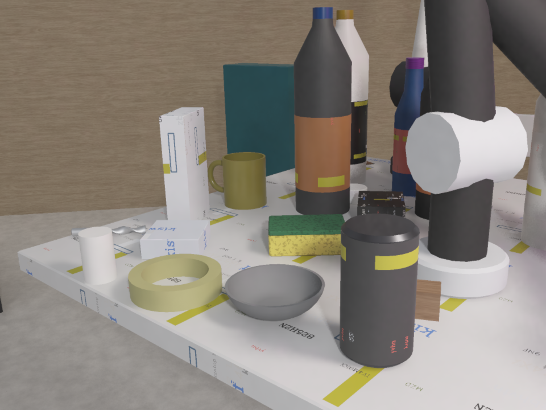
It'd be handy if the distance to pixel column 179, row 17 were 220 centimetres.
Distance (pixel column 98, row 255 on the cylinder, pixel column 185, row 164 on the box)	20.7 centimetres
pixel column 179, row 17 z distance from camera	371.8 centimetres
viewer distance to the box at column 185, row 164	81.1 centimetres
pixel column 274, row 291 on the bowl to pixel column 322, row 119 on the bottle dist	31.6 centimetres
